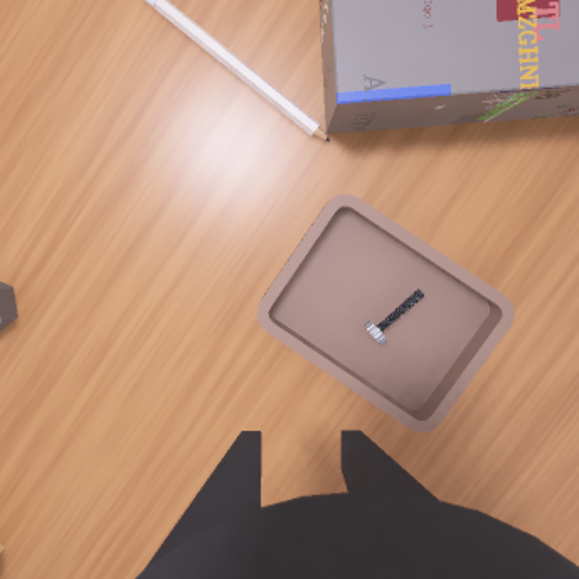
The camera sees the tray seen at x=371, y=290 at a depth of 267 mm.
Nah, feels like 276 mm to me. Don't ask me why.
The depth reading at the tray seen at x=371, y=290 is 267 mm.
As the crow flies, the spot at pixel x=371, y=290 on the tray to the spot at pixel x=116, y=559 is 226 mm.
